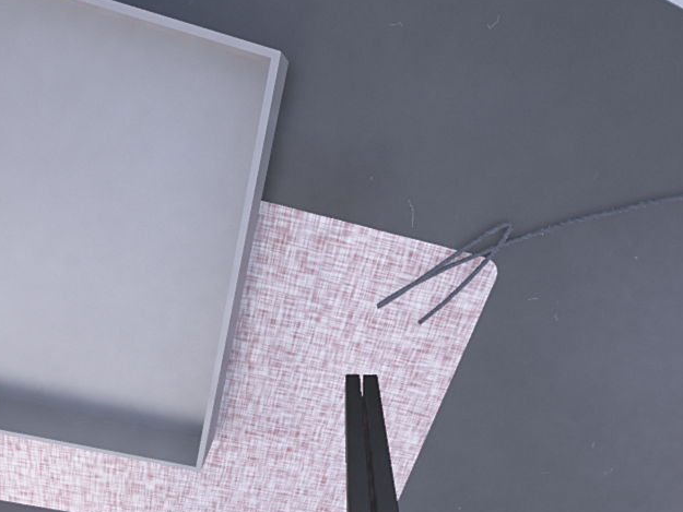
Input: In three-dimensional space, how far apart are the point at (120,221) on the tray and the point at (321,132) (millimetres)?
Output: 149 mm.
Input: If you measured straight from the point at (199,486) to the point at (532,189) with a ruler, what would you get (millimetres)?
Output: 376 mm.
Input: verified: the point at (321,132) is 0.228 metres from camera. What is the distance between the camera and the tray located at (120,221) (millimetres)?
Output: 243 mm.
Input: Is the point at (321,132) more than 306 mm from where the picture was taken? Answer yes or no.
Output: No.
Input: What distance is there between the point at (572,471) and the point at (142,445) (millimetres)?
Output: 374 mm.
